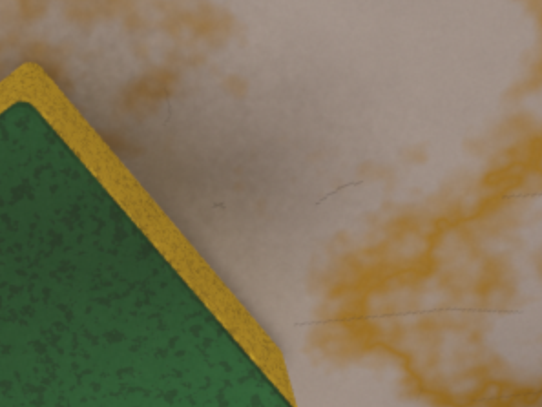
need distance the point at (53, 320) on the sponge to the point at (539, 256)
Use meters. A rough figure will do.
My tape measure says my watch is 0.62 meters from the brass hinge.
Approximately 0.13 meters
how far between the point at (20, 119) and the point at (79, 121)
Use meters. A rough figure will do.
Approximately 0.03 meters
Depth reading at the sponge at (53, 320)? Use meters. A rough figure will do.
Approximately 0.25 meters
